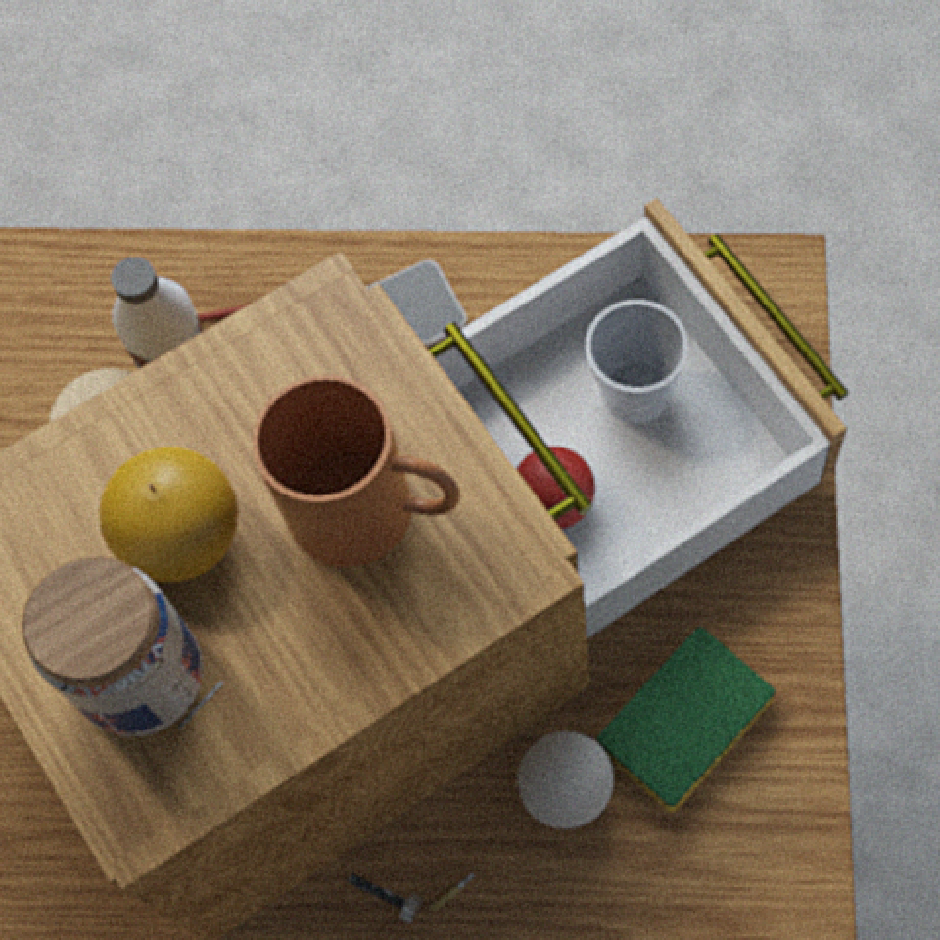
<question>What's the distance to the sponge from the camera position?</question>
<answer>Approx. 1.252 m</answer>
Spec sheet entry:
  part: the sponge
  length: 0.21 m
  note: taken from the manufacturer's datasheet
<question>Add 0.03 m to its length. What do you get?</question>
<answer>0.24 m</answer>
